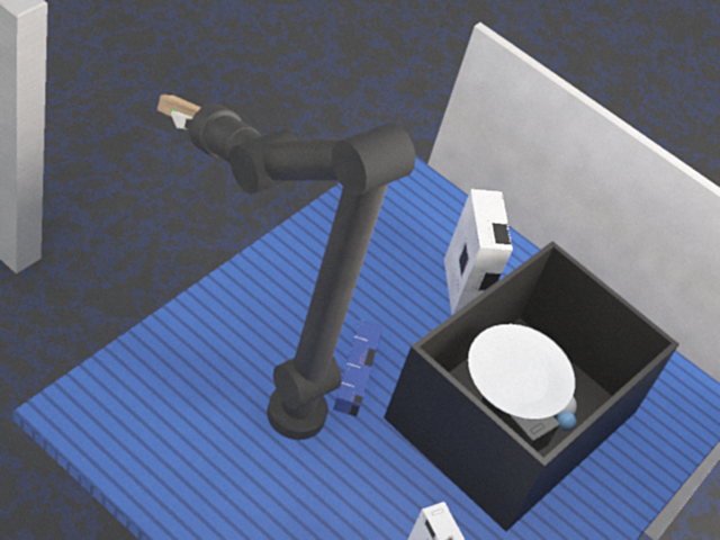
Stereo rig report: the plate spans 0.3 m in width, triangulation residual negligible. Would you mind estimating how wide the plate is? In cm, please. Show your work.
True size = 30.0 cm (from the question)
So the width is 30.0 cm.
